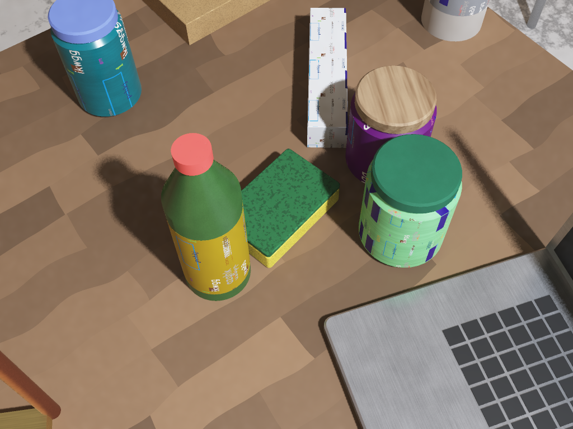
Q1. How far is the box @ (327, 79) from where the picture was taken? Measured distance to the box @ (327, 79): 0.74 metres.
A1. 0.74 metres.

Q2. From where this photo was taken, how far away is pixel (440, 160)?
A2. 0.584 metres.

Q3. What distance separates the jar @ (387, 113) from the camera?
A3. 0.622 metres.

